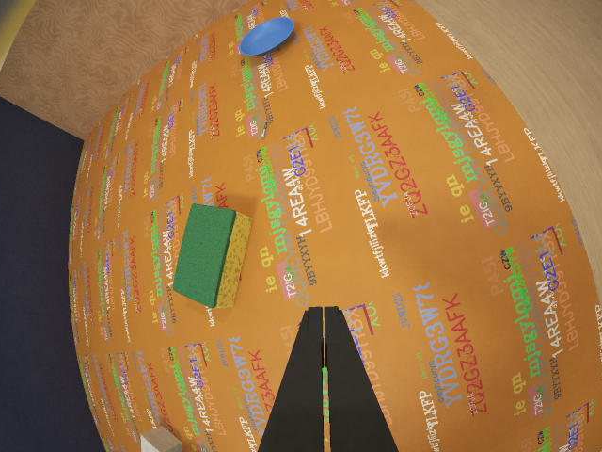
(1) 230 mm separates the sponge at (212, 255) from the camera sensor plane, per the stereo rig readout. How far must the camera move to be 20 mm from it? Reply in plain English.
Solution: That would be 210 mm.
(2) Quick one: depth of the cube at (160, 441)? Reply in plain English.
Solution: The range from the camera to the cube at (160, 441) is 227 mm.
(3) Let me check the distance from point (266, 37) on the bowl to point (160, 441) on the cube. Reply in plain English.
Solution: Straight-line distance, point (266, 37) on the bowl to point (160, 441) on the cube: 587 mm.
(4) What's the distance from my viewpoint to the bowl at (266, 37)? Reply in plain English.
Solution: The distance from the camera to the bowl at (266, 37) is 329 mm.
